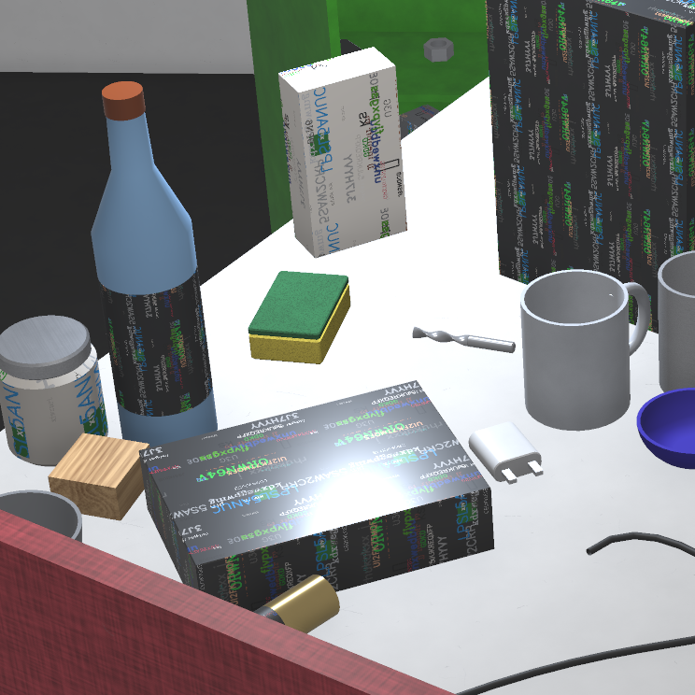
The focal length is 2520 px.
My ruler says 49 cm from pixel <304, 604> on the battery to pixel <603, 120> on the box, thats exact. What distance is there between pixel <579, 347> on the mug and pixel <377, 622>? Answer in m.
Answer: 0.28
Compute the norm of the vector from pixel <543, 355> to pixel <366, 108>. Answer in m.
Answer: 0.34
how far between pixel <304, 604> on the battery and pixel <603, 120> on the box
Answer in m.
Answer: 0.49
